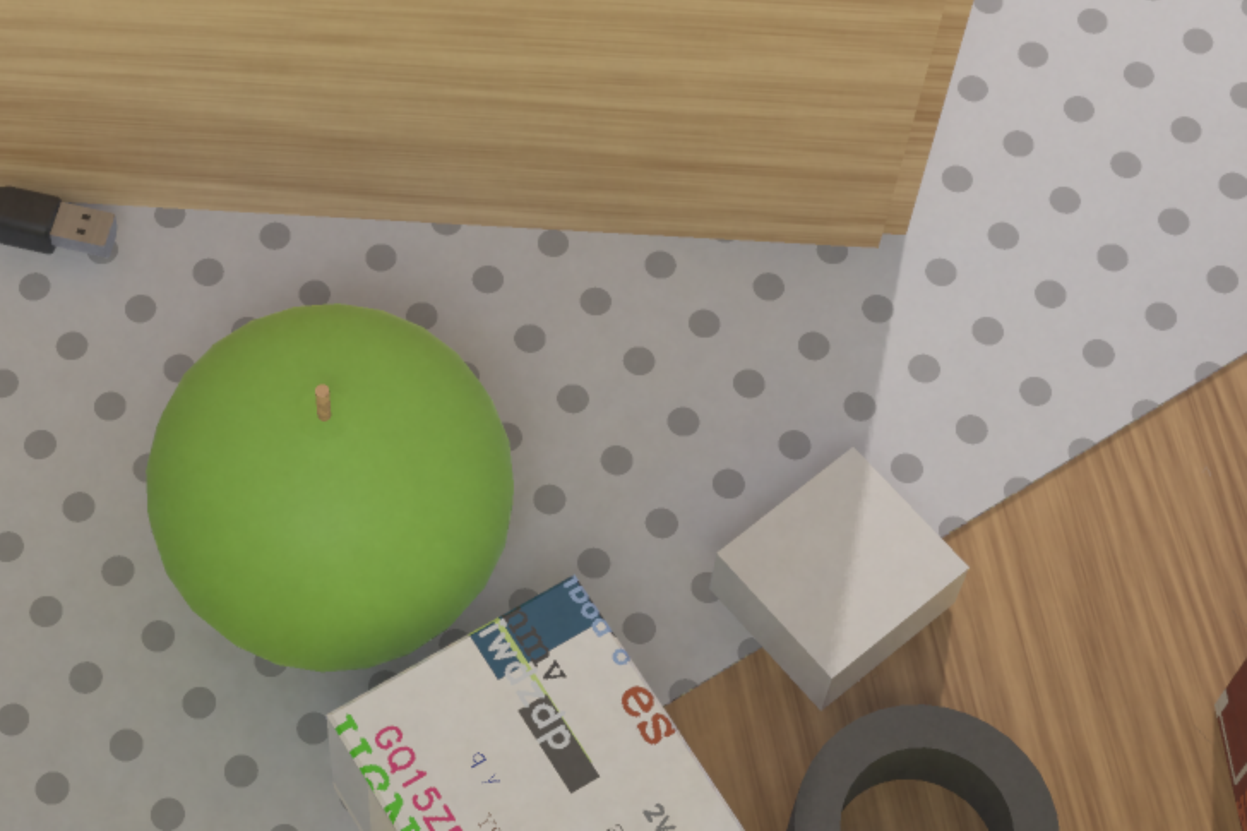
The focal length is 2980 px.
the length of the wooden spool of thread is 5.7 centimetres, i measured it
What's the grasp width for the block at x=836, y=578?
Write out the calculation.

Distance: about 57.7 cm
Edges: (761, 645), (910, 509)
Size in the image = sqrt((910 - 761)^2 + (645 - 509)^2) = 202 px
Real size = distance * size in the image / focal length = 57.7 * 202 / 2980 = 3.9 cm
